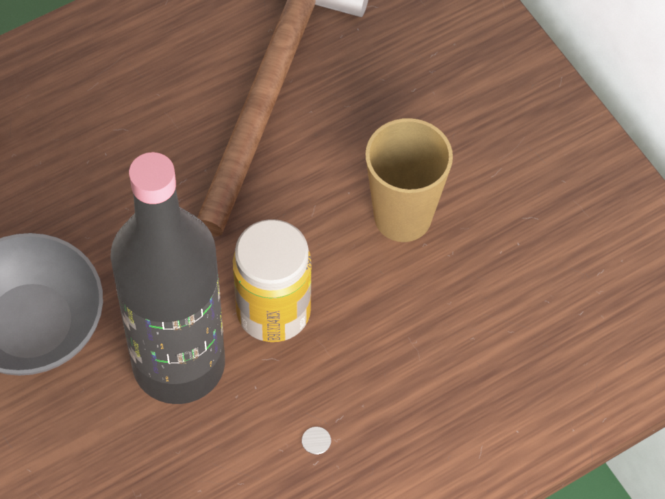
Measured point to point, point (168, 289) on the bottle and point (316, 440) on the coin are 0.22 m apart.
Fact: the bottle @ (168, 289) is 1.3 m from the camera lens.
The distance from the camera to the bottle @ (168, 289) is 1.3 m.
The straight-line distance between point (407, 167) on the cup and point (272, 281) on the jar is 0.2 m.
